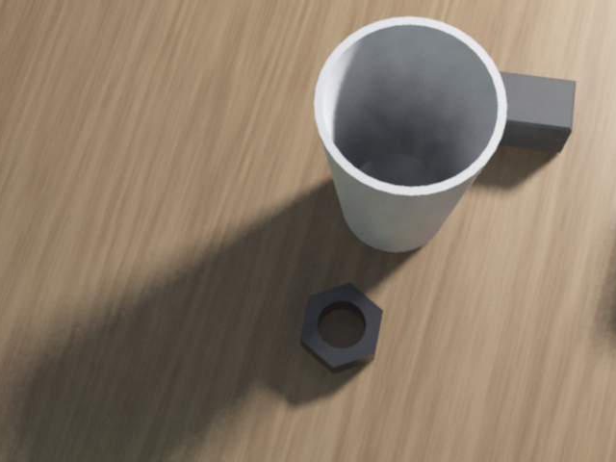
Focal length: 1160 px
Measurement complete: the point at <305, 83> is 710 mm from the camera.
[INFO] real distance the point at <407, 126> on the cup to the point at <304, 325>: 127 mm
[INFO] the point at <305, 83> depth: 710 mm
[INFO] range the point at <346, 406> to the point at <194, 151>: 178 mm
